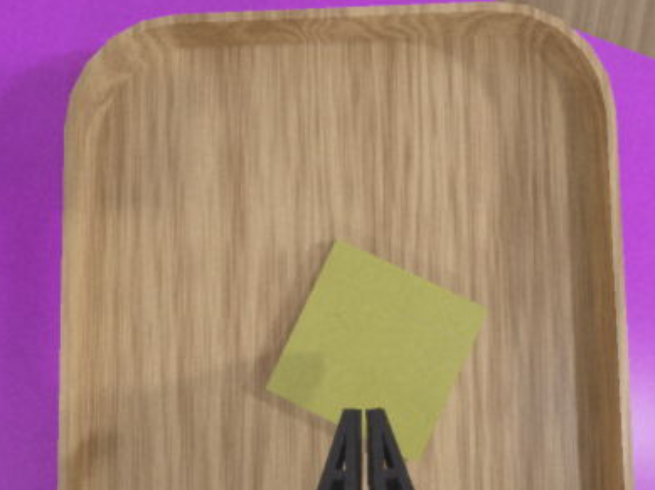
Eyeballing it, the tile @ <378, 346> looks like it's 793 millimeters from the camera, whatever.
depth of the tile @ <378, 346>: 160 millimeters
